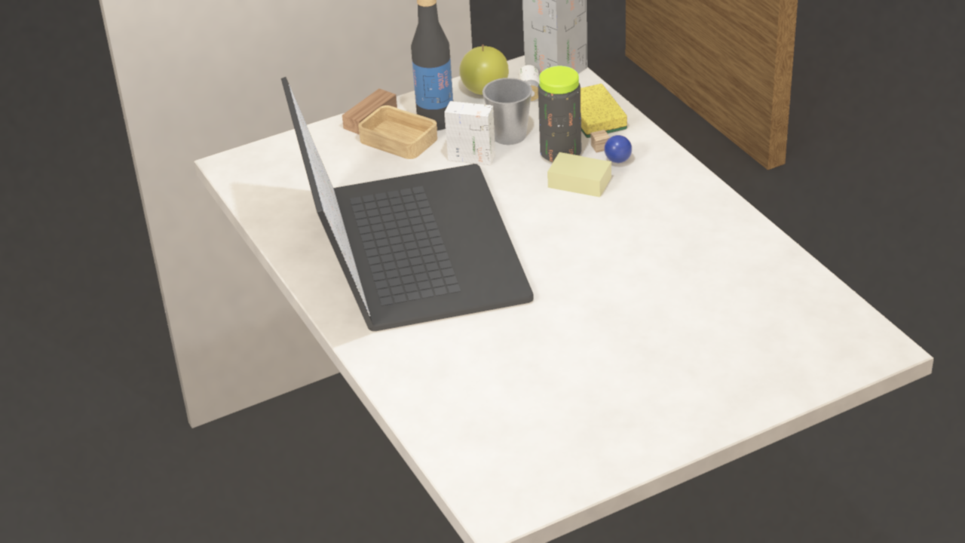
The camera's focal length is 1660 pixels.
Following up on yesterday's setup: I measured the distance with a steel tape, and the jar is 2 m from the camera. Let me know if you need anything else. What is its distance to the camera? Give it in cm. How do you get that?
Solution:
Distance from the camera ~ 200.0 cm, as given
So the depth is 200.0 cm.
